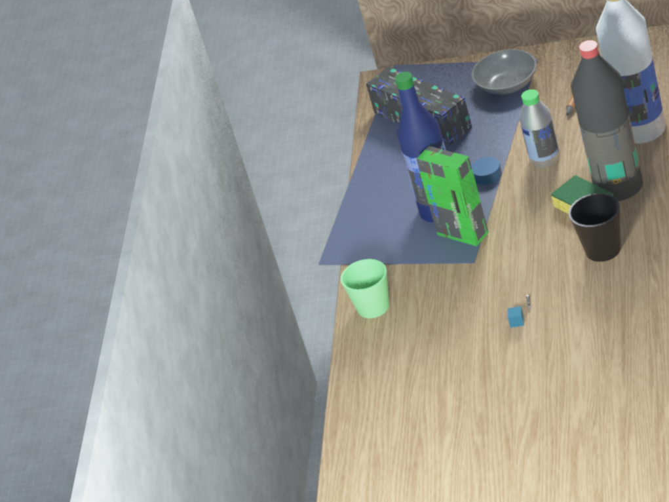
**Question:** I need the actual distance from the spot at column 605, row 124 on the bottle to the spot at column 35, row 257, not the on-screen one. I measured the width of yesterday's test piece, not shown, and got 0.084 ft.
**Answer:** Approx. 7 ft

